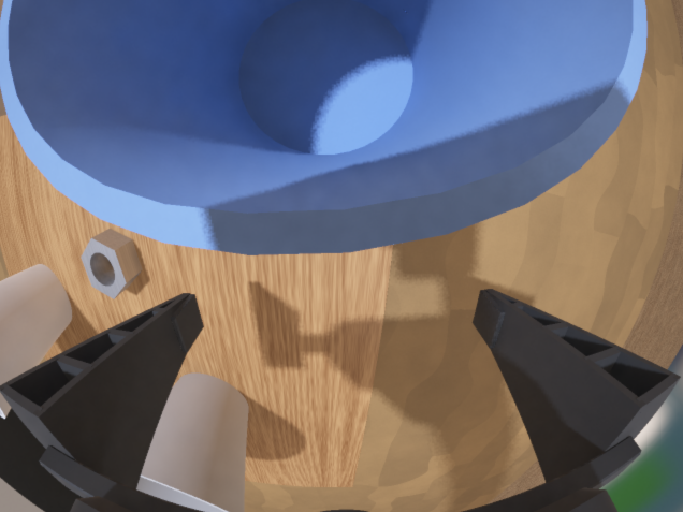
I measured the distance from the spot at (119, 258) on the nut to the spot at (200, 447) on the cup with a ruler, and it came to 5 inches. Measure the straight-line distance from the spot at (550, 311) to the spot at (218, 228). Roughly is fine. The spot at (550, 311) and the spot at (218, 228) are 10 inches apart.
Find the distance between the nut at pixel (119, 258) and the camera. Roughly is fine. The nut at pixel (119, 258) is at a depth of 5 inches.
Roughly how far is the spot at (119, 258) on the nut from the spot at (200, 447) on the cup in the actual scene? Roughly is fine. Measured point to point, the spot at (119, 258) on the nut and the spot at (200, 447) on the cup are 5 inches apart.
